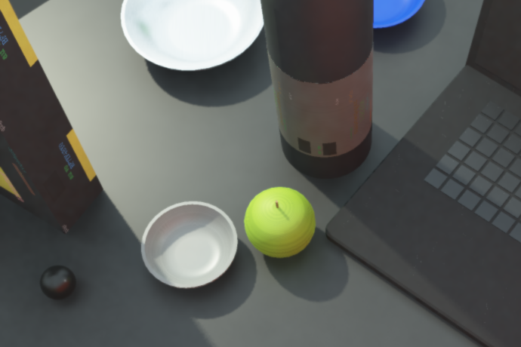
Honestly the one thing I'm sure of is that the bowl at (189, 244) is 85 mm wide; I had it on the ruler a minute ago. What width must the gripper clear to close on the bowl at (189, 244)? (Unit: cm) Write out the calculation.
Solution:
Real span ≈ 8.5 cm (given)
So the width is 8.5 cm.
